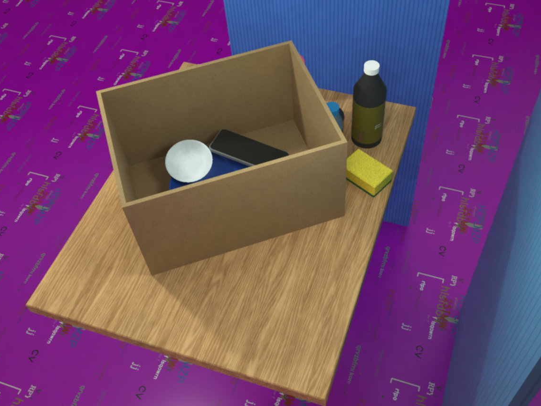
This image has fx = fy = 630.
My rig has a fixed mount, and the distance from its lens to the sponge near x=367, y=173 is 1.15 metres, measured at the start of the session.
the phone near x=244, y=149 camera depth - 1.18 metres
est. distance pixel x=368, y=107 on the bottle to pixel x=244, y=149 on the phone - 0.24 metres
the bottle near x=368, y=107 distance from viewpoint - 1.14 metres
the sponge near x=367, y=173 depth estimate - 1.15 metres
